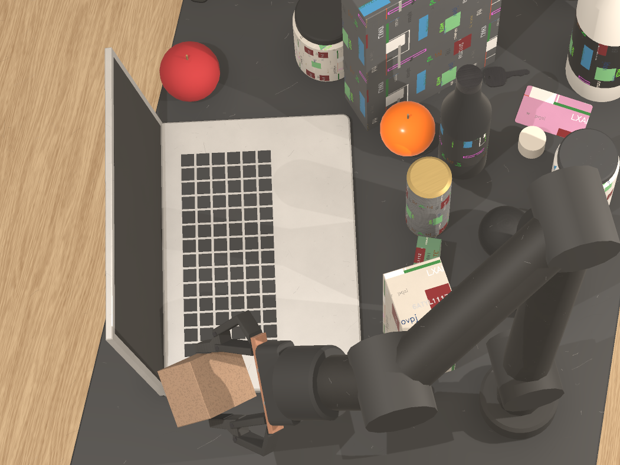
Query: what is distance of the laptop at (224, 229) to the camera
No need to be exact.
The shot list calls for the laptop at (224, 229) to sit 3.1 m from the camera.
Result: 2.5 m.
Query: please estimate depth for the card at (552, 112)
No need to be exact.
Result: 2.6 m.
